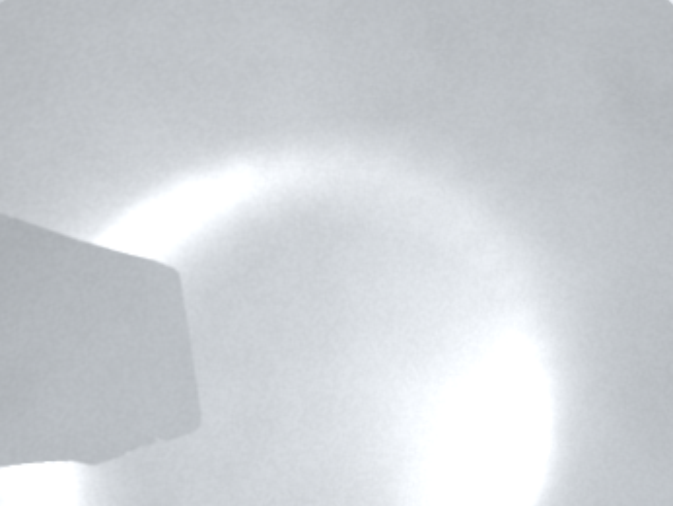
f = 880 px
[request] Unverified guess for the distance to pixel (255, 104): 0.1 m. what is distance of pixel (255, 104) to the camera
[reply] Maybe 0.13 m.
